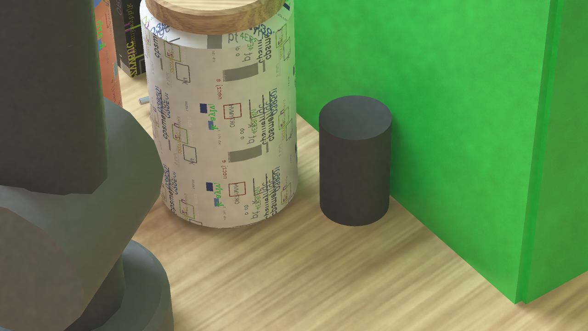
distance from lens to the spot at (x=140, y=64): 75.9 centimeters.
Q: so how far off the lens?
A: 75.9 centimeters.
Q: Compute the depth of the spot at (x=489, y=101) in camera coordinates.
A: 57.8 centimeters.
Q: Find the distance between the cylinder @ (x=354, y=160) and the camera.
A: 63.8 centimeters.
